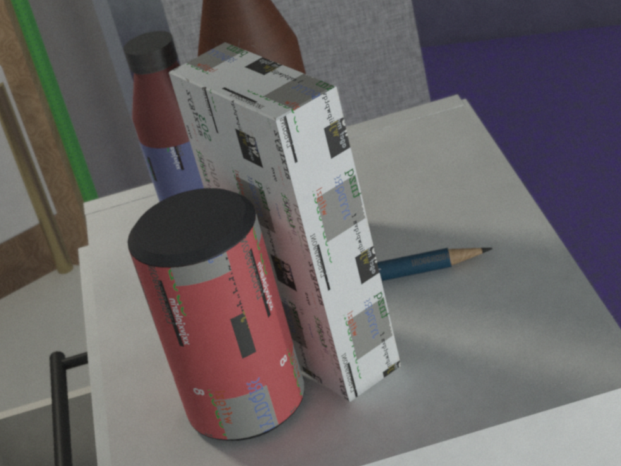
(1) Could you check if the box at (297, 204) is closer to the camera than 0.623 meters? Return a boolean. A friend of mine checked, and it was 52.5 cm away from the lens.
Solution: True.
